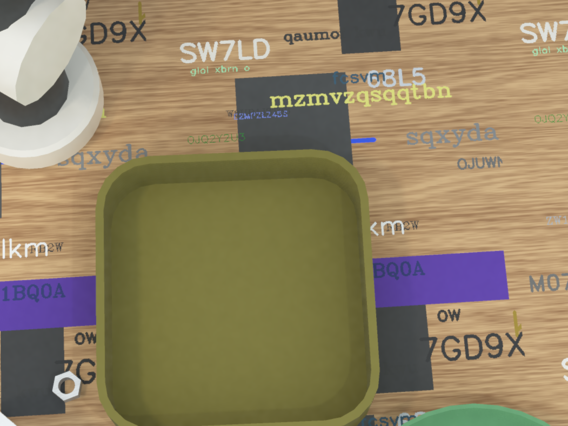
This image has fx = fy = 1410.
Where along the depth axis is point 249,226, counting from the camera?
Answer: 107.8 cm.
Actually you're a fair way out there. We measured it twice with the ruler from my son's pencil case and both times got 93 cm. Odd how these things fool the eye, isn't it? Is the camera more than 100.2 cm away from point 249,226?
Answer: Nope.
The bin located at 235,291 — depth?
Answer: 91.7 cm.
